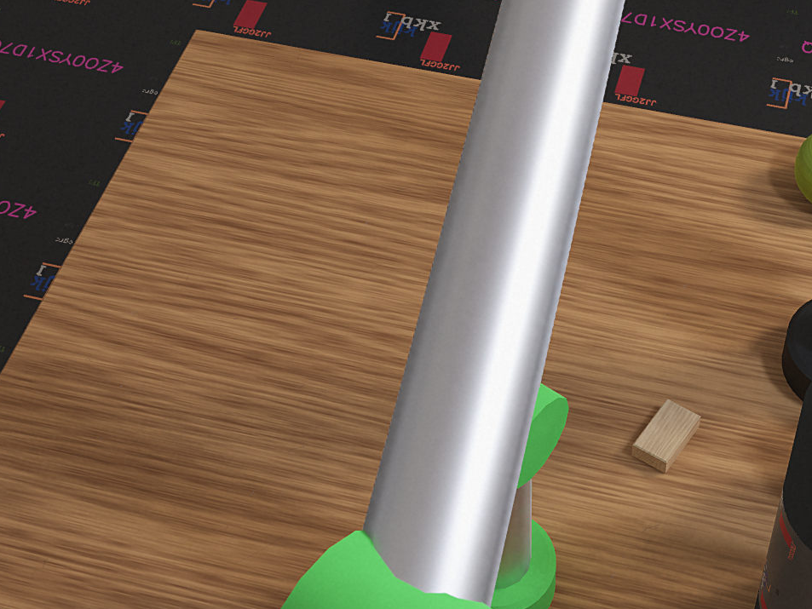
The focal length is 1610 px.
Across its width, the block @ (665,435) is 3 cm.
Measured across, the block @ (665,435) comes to 3 cm.
